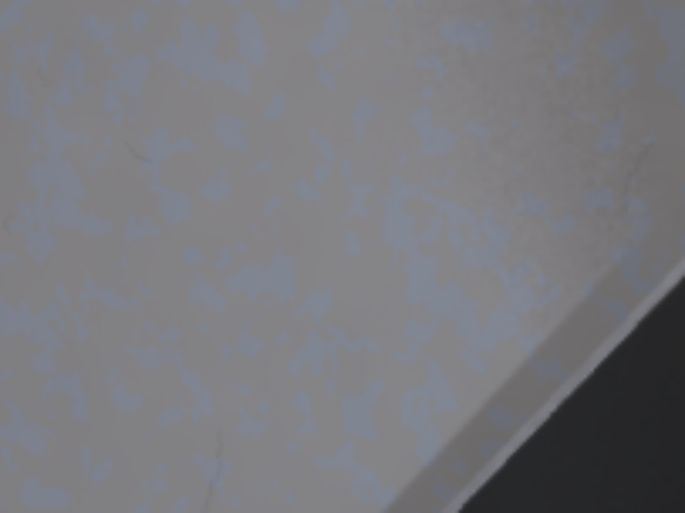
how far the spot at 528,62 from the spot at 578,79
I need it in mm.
9 mm
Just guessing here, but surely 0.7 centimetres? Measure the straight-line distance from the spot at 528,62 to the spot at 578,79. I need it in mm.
9 mm
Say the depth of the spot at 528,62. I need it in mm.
230 mm
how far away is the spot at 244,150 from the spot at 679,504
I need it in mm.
95 mm
